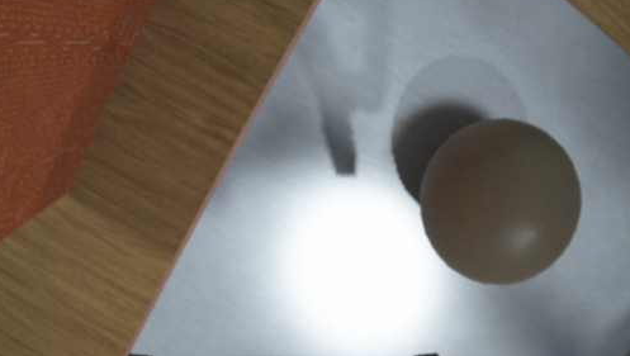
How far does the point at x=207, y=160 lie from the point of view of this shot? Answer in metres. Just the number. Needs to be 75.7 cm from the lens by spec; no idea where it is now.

1.051

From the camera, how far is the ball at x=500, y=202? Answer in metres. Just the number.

0.141

